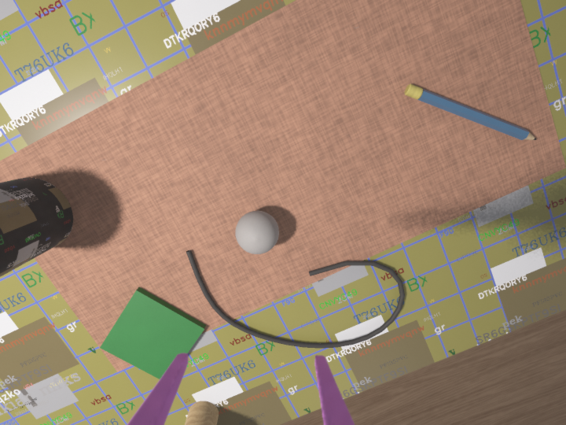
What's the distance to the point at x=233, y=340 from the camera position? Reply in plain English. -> Close to 15.4 inches.
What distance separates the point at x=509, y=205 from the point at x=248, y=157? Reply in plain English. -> I get 10.9 inches.
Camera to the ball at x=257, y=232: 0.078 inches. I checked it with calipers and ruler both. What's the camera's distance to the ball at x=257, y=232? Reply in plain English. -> Roughly 12.3 inches. The 0.078 inches figure must have the wrong number or unit.
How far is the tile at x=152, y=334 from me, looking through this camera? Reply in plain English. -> I'd estimate 14.8 inches.
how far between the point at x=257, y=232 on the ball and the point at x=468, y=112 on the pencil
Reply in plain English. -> Estimated: 9 inches.
